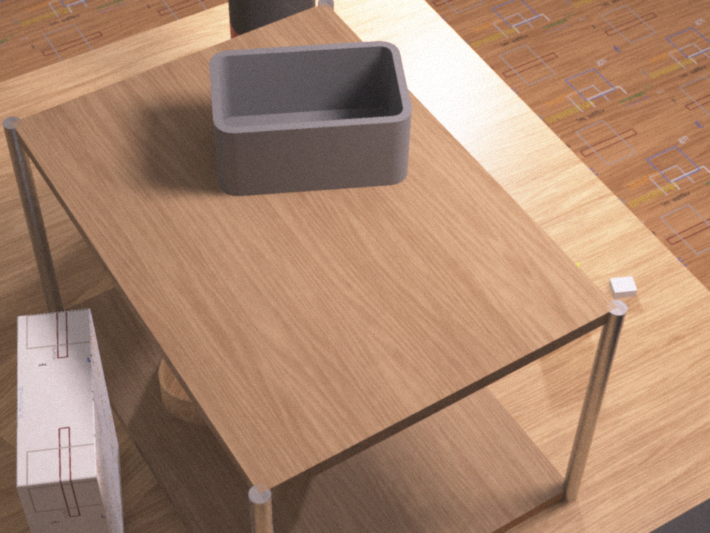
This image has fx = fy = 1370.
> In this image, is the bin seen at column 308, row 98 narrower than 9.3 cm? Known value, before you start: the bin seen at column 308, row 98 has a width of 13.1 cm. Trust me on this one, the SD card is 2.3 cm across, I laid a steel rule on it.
no
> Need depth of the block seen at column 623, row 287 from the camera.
around 118.7 cm
